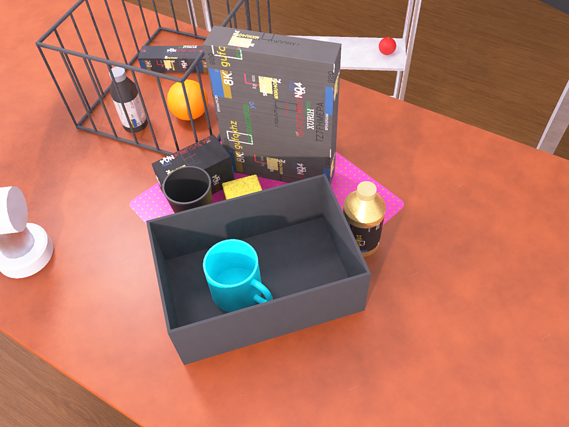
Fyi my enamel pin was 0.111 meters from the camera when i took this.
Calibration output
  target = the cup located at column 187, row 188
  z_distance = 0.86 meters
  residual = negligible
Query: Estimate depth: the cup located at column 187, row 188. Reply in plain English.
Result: The z-distance from the camera to the cup located at column 187, row 188 is 0.86 meters.
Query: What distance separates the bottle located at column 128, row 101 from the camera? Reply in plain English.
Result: The bottle located at column 128, row 101 sits 0.956 meters from the camera.
